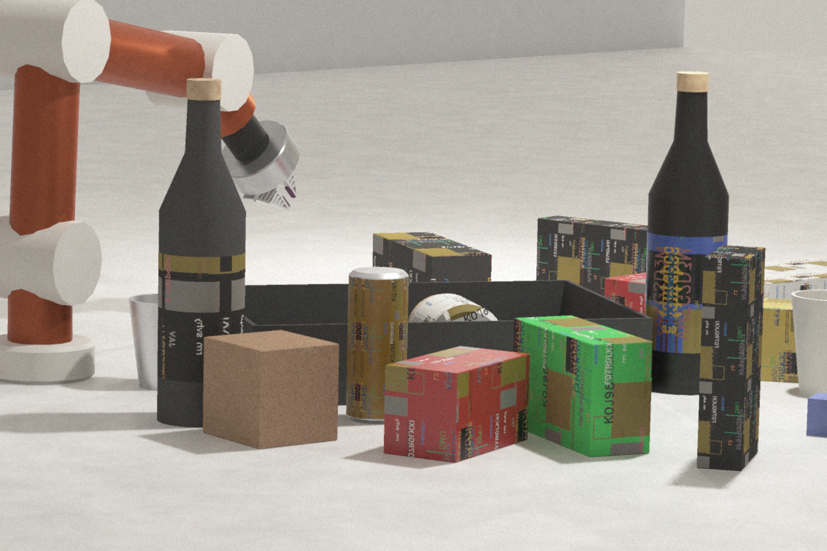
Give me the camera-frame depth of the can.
approximately 2.71 meters
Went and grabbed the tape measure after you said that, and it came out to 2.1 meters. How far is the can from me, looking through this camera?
2.1 meters
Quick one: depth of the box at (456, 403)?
approximately 1.98 meters
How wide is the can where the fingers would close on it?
approximately 0.04 meters
